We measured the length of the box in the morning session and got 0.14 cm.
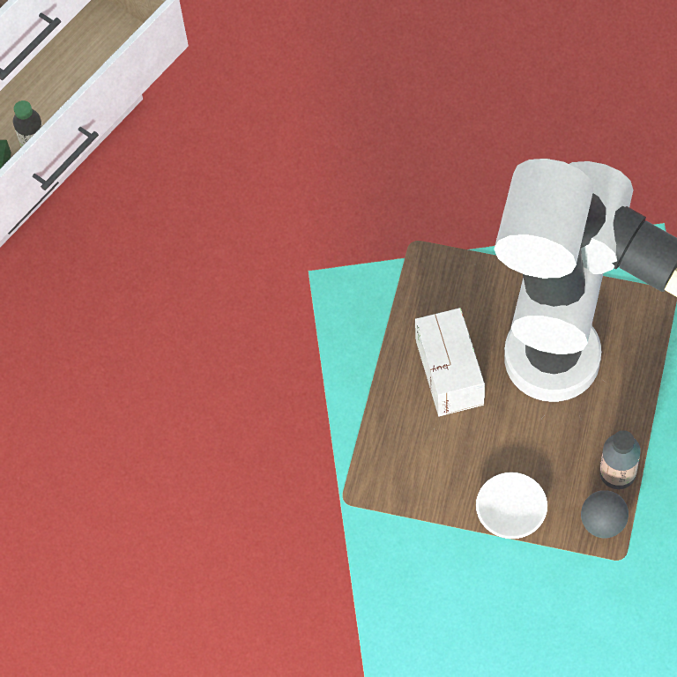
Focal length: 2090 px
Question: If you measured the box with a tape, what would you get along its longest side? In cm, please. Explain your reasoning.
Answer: 0.14 cm can't be right, so I'll go by the picture.
Depth ≈ 302.3 cm
Opposite edges: (435, 313), (464, 409)
Apparent size = sqrt((464 - 435)^2 + (409 - 313)^2) = 100 px
Real size = depth * apparent size / focal length = 302.3 * 100 / 2090 = 14.5 cm
